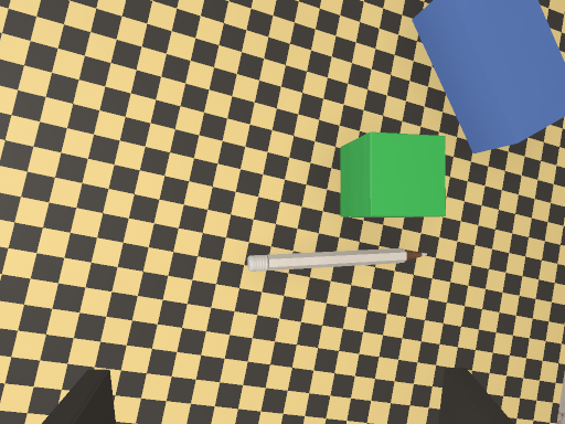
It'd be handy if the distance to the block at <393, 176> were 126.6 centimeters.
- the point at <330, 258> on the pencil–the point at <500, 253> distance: 13.1 centimeters
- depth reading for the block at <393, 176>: 22.1 centimeters
